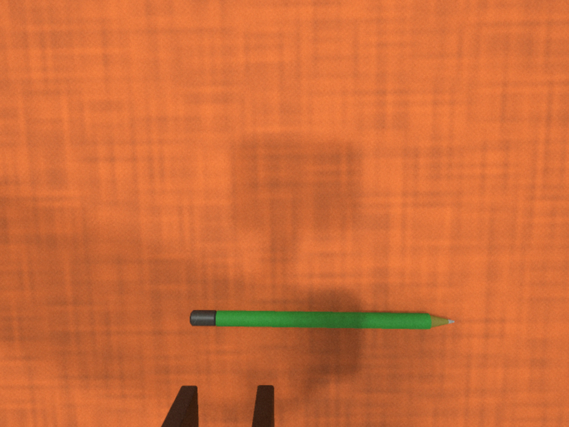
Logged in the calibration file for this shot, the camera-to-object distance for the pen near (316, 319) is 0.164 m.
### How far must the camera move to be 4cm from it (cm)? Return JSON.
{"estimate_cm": 12.4}

